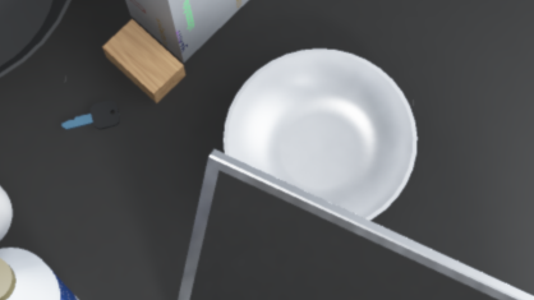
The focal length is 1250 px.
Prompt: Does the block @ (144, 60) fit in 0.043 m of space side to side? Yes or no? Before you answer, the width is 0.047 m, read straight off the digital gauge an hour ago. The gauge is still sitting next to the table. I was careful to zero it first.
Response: No

